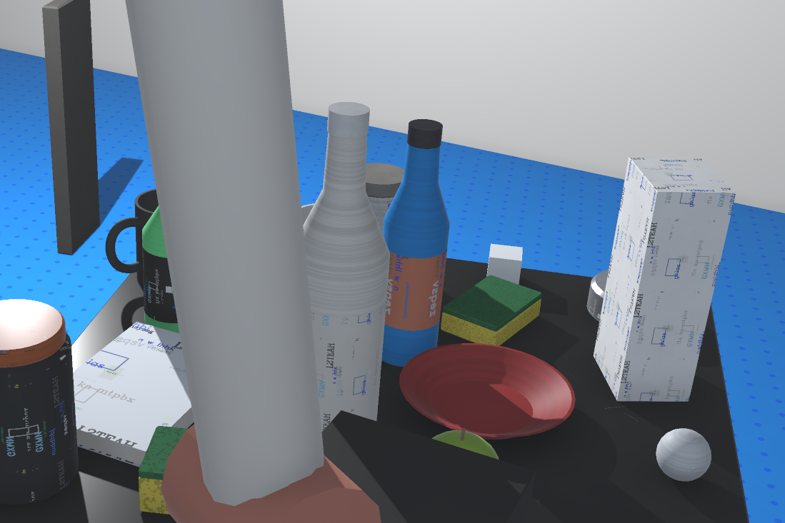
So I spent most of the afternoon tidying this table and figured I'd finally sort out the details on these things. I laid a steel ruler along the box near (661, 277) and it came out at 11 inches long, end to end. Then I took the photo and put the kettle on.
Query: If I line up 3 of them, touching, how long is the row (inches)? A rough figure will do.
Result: 33
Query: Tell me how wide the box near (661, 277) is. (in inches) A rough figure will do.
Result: 5
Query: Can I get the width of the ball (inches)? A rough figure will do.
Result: 2
